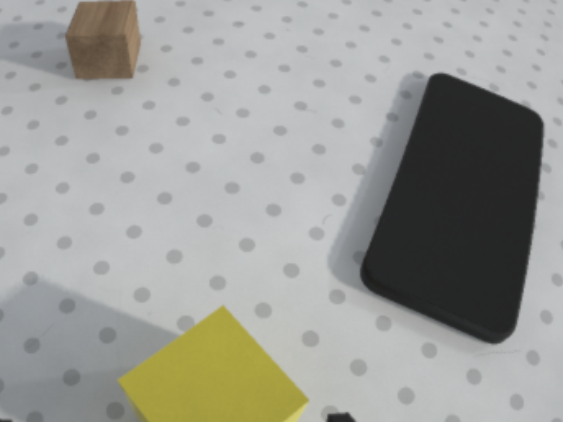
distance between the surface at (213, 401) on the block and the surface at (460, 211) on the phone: 142mm
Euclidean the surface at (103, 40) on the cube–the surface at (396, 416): 217mm
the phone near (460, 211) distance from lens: 236mm
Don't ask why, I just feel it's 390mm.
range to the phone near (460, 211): 236mm
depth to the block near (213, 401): 147mm
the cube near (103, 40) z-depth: 255mm
